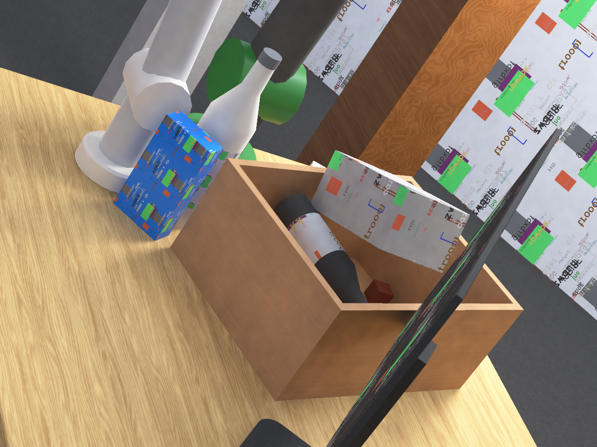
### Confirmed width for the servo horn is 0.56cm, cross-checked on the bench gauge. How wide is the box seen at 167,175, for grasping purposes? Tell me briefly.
The box seen at 167,175: about 9cm.

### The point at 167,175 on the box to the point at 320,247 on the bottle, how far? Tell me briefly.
About 24cm.

